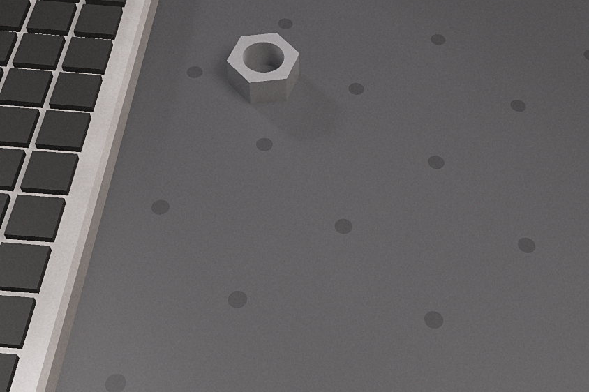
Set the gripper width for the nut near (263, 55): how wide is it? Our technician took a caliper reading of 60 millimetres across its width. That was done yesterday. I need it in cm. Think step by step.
Physical size ≈ 6.0 cm, as given
There's nothing to calculate: the width is 6.0 cm.
